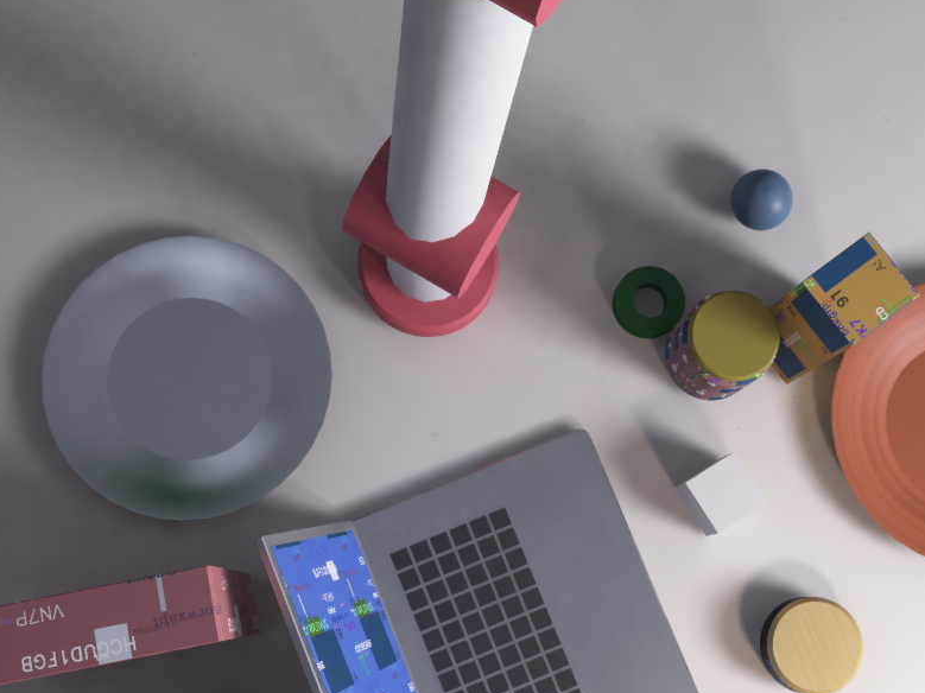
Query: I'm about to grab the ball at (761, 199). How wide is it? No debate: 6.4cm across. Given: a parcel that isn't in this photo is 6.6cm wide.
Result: 6.4cm
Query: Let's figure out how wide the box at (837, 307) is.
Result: about 7.5cm
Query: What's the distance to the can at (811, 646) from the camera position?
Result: about 145.1cm
